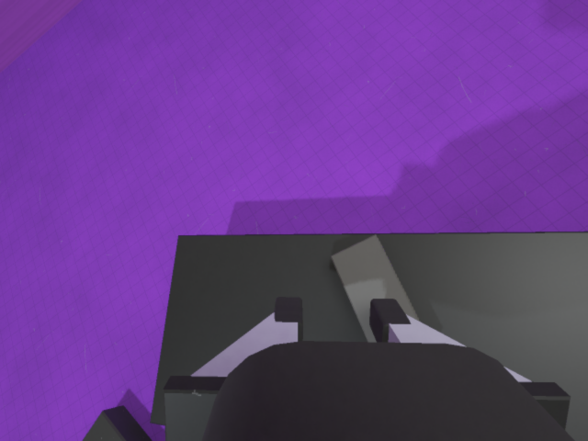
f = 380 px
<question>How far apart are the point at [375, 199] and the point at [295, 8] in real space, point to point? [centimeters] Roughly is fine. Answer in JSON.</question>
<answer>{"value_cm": 17}</answer>
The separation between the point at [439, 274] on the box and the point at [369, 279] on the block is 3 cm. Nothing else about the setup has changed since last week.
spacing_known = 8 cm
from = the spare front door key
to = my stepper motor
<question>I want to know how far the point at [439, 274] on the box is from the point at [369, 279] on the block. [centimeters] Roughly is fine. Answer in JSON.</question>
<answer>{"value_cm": 3}</answer>
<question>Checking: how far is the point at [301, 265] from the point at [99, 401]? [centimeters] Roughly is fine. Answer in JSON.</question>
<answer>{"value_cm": 18}</answer>
